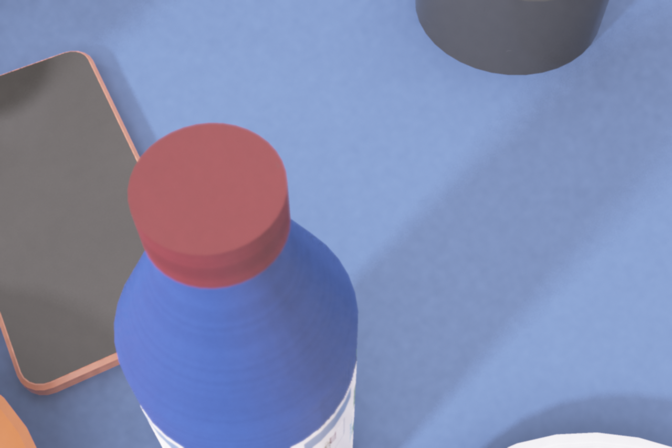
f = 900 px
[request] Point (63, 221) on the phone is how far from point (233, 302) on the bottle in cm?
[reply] 21.6
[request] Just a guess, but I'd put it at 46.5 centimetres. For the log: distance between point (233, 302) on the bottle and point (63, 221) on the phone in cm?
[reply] 21.6
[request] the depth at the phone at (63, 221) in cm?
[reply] 37.4
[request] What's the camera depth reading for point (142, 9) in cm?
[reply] 44.9
